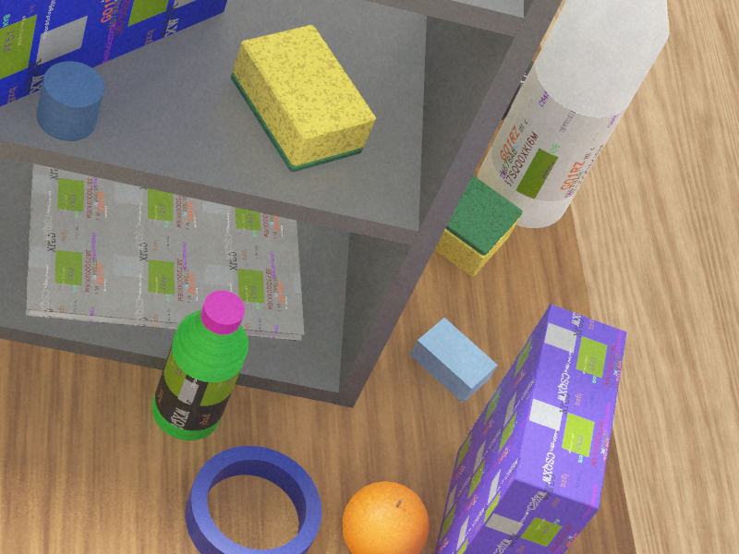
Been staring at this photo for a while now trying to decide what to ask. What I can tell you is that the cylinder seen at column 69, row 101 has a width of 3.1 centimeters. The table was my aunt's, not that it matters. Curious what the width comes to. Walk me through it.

Physical size = 3.1 cm (your figure)
So the width is 3.1 cm.
